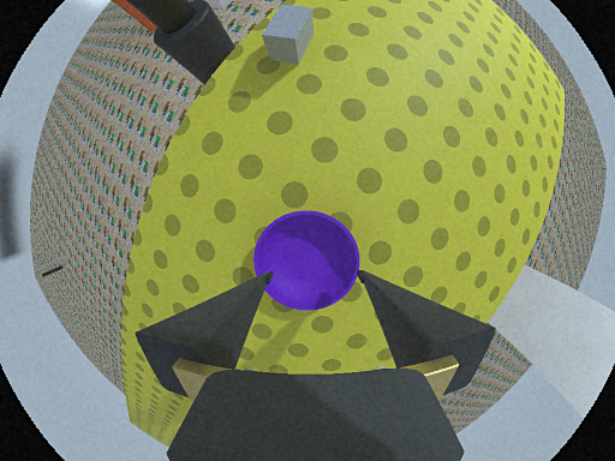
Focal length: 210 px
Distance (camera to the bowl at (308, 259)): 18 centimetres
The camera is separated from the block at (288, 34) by 11 centimetres.
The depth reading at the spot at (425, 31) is 13 centimetres.
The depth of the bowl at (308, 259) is 18 centimetres.
